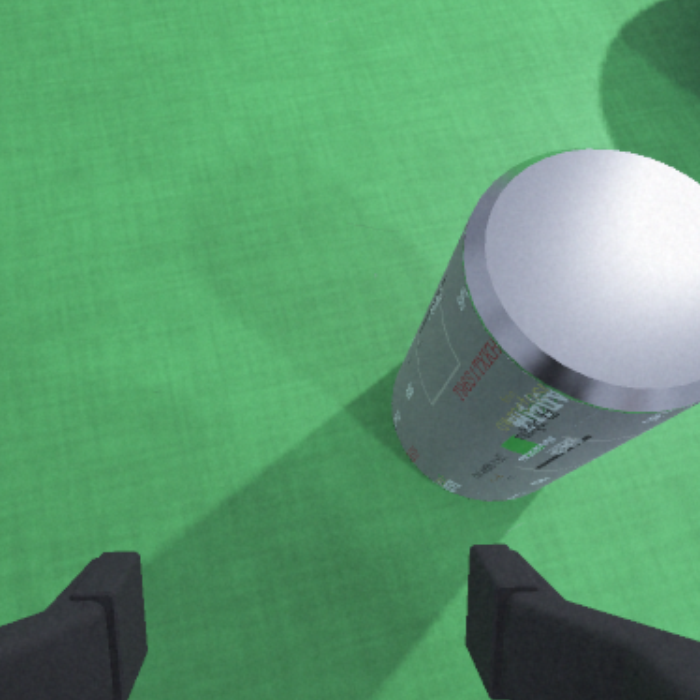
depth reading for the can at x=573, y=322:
5.6 inches
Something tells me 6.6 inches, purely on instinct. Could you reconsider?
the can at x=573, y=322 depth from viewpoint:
5.6 inches
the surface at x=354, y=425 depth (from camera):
9.6 inches
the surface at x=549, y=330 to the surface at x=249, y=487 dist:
5.2 inches
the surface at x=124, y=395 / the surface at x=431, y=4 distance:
10.5 inches
